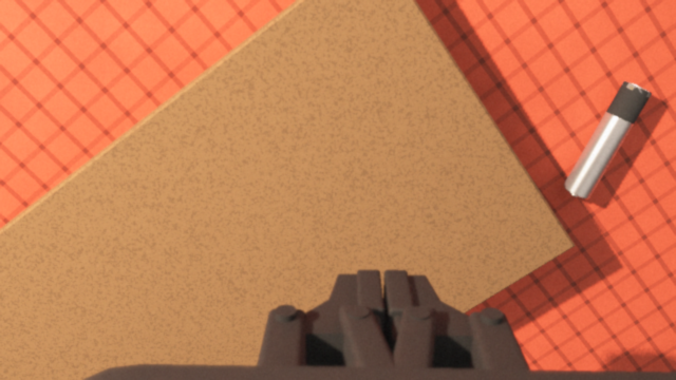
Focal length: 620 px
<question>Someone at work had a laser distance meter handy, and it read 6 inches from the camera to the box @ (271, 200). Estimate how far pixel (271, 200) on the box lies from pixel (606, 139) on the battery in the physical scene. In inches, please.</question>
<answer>~3.5 inches</answer>
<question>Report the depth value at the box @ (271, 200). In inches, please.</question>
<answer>6 inches</answer>
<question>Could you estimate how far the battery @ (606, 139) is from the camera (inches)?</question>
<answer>~6.3 inches</answer>
